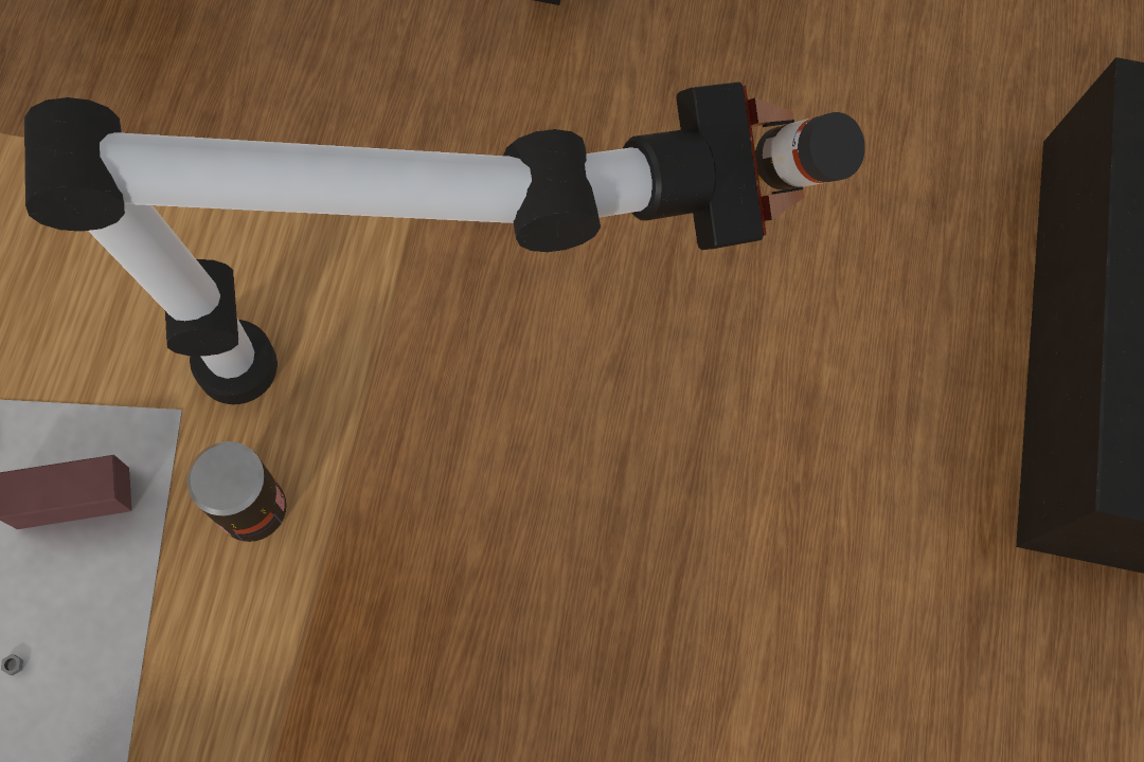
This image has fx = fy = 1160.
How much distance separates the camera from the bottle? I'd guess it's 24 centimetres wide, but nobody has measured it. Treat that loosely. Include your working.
True span ≈ 4.8 cm
Edges: (804, 119), (815, 183)
Apparent span = sqrt((815 - 804)^2 + (183 - 119)^2) = 65 px
Distance from the camera = focal length * true span / apparent span = 1160 * 4.8 / 65 = 85.7 cm
